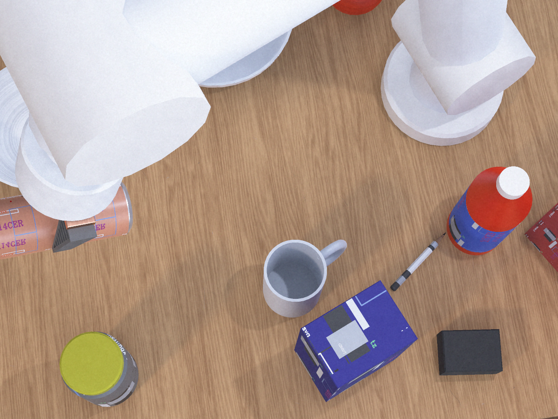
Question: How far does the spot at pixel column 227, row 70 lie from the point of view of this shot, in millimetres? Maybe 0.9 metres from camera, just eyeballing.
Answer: About 1216 millimetres.

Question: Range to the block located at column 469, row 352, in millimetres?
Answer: About 1110 millimetres.

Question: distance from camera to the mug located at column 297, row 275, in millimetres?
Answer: About 1159 millimetres.

